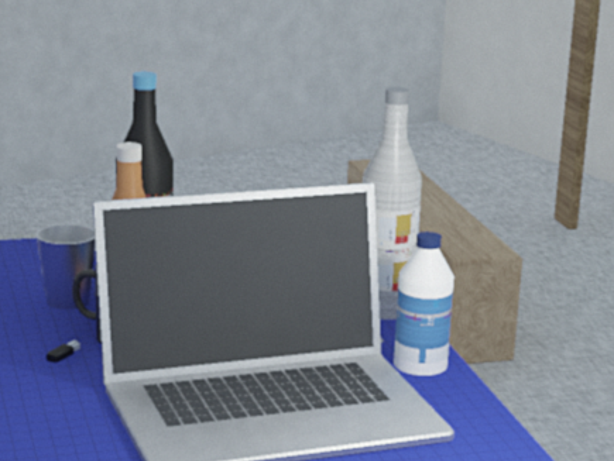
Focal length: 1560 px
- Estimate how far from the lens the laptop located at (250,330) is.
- Around 186 centimetres
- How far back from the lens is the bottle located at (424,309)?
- Around 186 centimetres
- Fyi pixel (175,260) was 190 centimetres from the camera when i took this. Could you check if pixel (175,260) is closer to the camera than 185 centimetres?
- Nope
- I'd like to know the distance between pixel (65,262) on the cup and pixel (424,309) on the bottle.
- Around 50 centimetres
